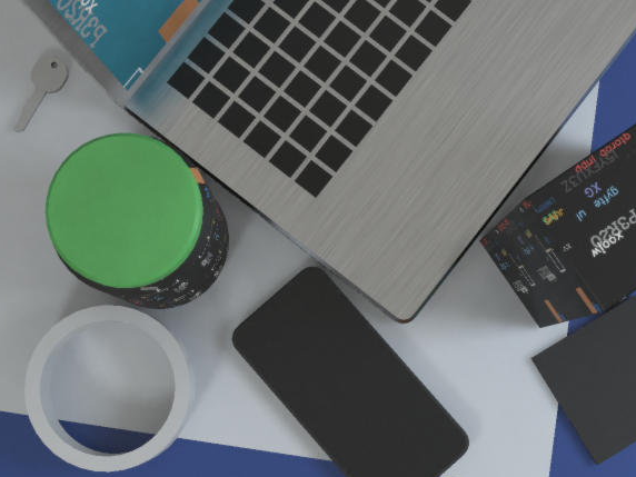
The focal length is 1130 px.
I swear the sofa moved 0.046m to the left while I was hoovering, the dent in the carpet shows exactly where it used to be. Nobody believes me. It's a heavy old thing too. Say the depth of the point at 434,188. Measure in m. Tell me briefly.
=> Roughly 0.657m from the viewpoint.
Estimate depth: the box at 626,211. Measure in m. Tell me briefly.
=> Estimated at 0.509m.
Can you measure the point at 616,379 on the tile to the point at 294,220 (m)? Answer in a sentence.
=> My estimate is 0.208m.
